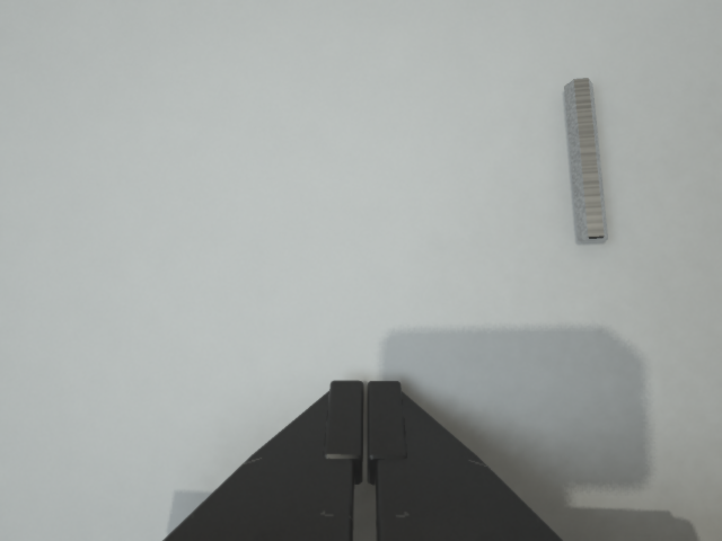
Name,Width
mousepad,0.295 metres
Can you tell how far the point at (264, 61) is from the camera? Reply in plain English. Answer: Estimated at 0.144 metres.
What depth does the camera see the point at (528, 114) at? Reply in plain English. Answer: Maybe 0.129 metres.
